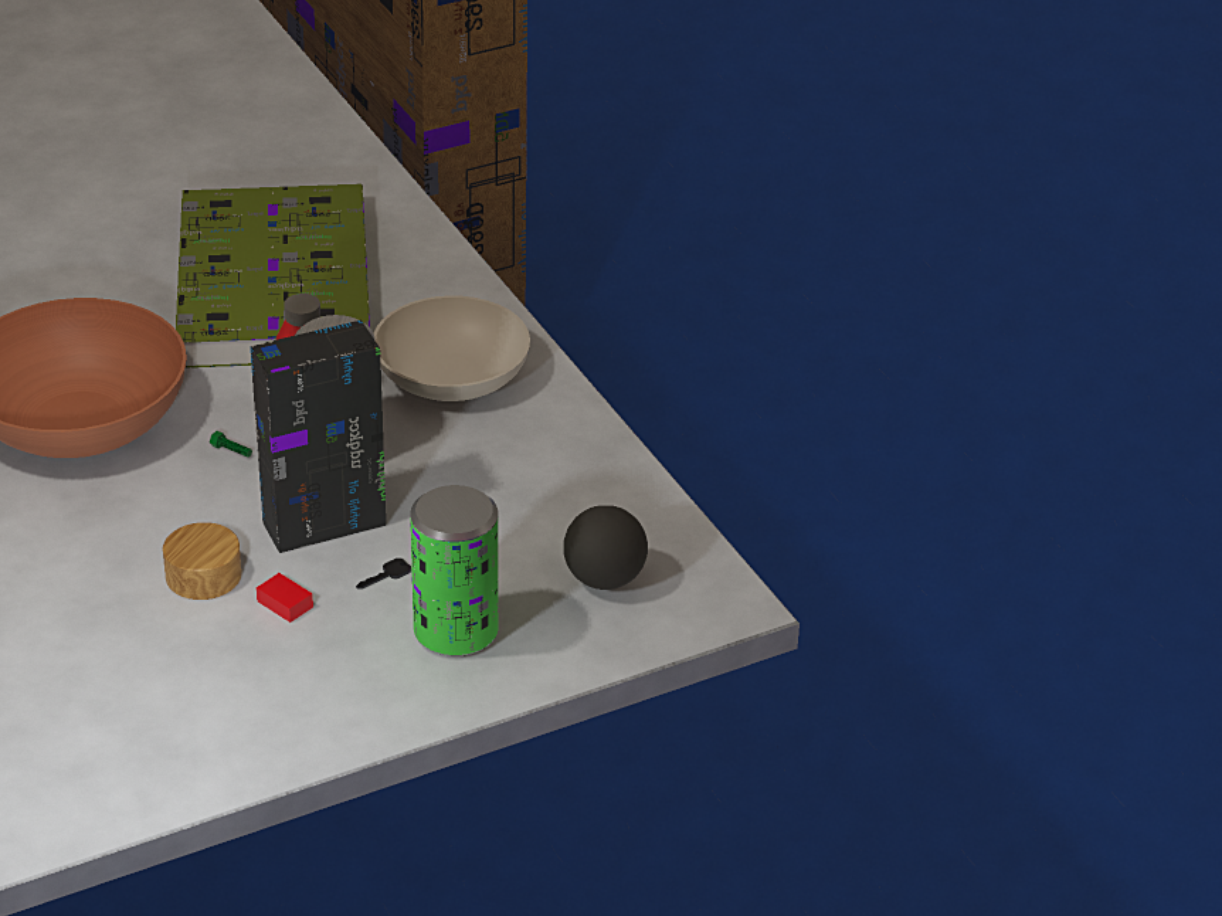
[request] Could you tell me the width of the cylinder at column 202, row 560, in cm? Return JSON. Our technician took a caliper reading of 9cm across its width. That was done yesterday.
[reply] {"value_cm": 9}
